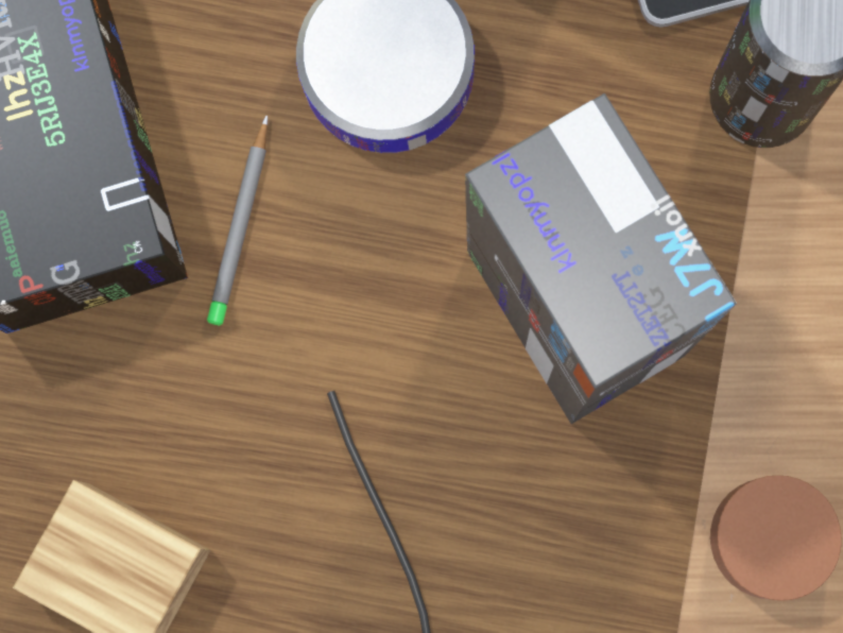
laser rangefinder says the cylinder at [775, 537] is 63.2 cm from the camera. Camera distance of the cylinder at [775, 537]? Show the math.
Distance from the camera = 63.2 cm (from the question)
No estimate is needed, so the answer is 63.2 cm.
